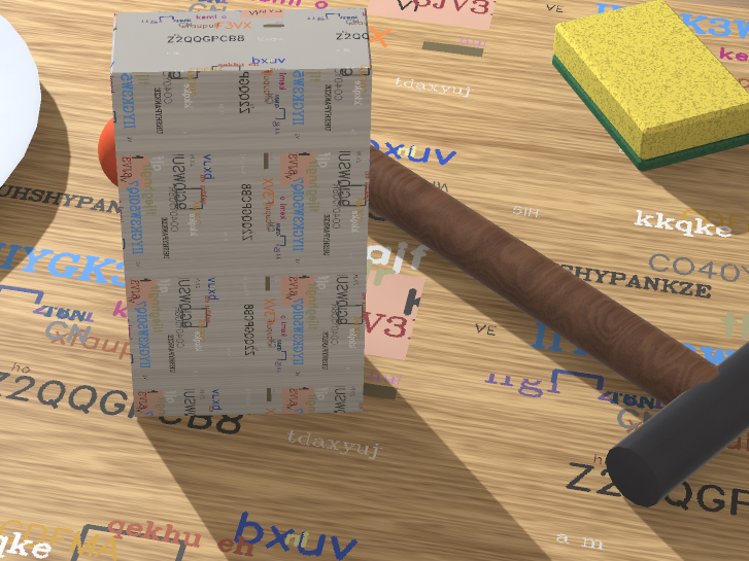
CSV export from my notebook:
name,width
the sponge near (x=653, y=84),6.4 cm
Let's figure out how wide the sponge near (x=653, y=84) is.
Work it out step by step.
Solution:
Real span: about 6.4 cm (from the question)
Answer: 6.4 cm
